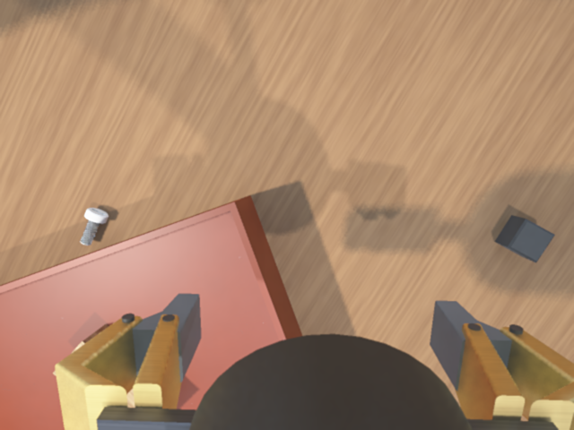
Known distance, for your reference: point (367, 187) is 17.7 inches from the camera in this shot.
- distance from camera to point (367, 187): 17.7 inches
